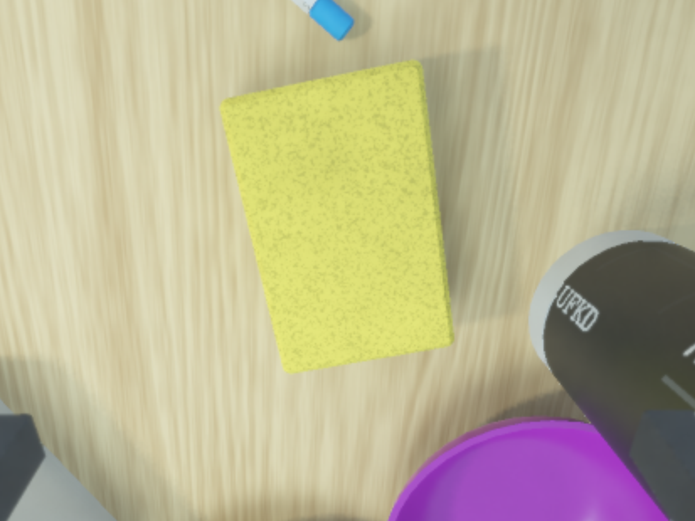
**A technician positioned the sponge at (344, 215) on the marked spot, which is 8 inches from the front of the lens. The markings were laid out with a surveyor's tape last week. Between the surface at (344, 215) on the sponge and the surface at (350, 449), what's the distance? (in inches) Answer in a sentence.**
The segment joining the surface at (344, 215) on the sponge and the surface at (350, 449) has a length of 5 inches.

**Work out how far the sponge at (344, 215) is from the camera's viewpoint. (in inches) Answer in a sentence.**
The sponge at (344, 215) is at a depth of 8 inches.

